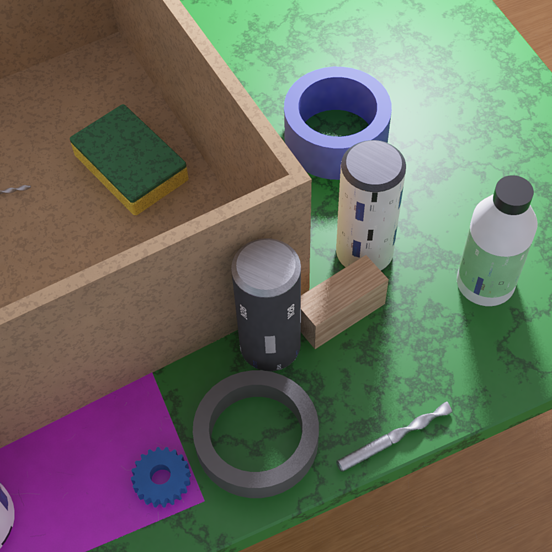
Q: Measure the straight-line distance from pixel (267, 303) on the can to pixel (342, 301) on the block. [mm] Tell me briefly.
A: About 110 mm apart.
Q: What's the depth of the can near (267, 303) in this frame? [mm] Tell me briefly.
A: Depth: 734 mm.
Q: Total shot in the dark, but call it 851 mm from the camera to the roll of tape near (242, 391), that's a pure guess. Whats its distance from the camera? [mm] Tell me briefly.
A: Approximately 811 mm.
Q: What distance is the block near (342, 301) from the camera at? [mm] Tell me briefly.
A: 825 mm from the camera.
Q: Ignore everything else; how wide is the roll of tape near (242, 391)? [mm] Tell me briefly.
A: The roll of tape near (242, 391): about 101 mm.
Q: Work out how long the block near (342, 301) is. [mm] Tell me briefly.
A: I make the block near (342, 301) about 84 mm.
